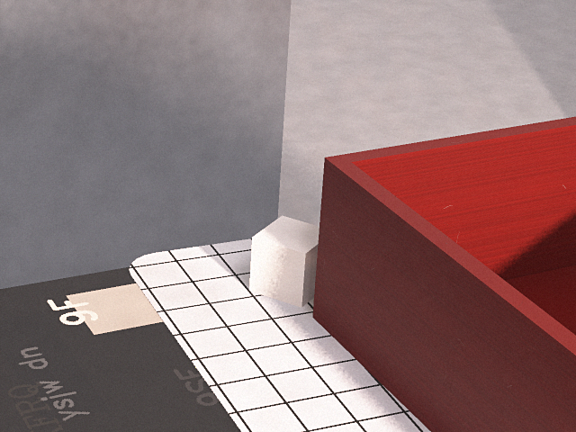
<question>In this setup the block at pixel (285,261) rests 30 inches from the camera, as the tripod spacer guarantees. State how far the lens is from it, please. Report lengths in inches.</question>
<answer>30 inches.</answer>
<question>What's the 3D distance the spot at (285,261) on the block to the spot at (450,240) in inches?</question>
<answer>Approx. 5.2 inches.</answer>
